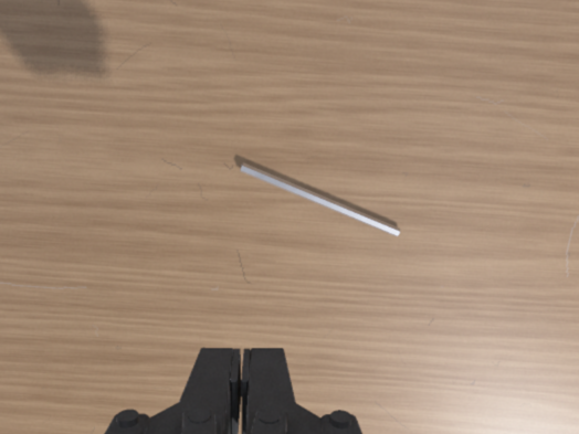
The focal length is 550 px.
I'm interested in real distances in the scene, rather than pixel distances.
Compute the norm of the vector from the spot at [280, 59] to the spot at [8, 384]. roughly 0.178 m
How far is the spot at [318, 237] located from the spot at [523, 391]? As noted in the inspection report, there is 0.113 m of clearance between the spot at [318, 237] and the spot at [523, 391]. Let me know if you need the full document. 0.113 m
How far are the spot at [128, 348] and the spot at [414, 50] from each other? roughly 0.165 m
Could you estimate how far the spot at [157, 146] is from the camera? roughly 0.209 m
